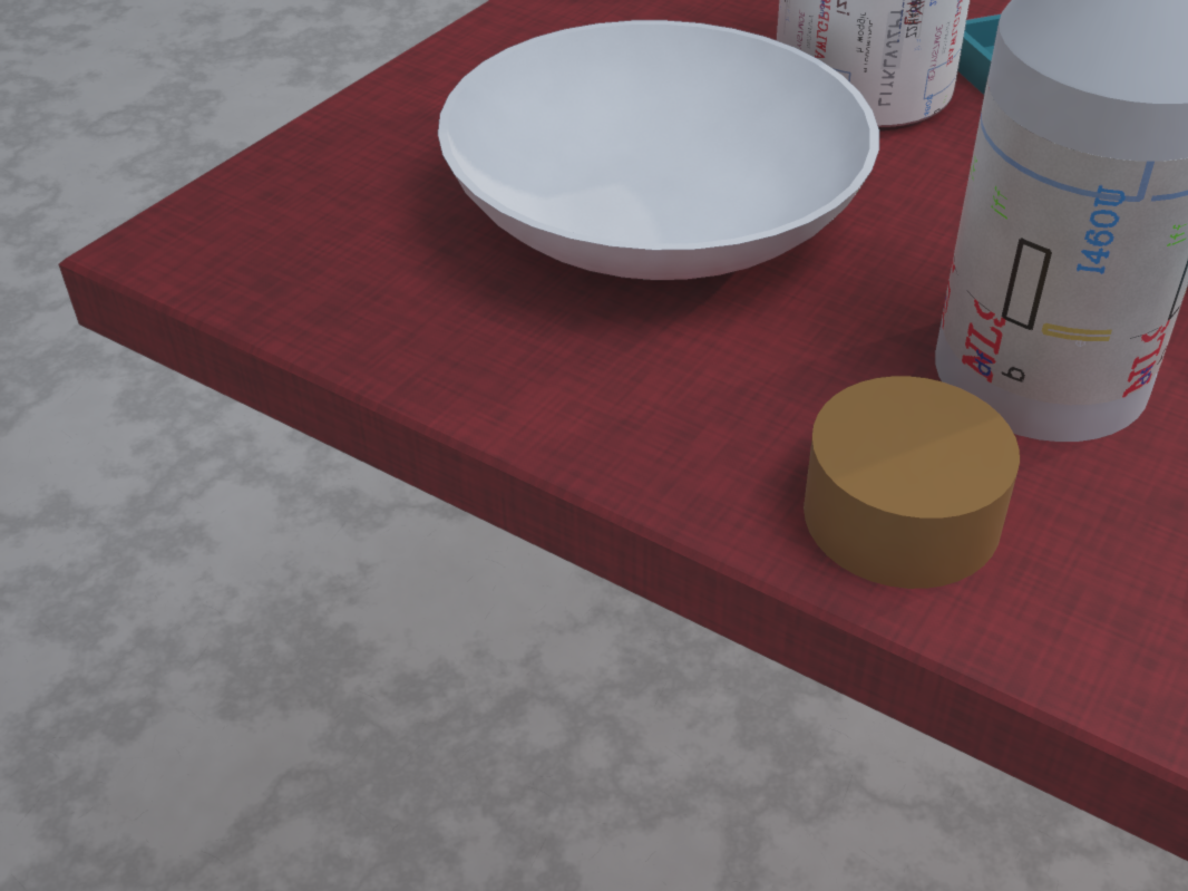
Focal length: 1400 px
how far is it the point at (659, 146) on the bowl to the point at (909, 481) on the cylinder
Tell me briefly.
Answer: Approximately 9 in.
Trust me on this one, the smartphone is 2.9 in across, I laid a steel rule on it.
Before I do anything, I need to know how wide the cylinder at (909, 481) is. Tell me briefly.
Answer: Probably around 2 in.
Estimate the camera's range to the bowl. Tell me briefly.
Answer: Depth: 21 in.
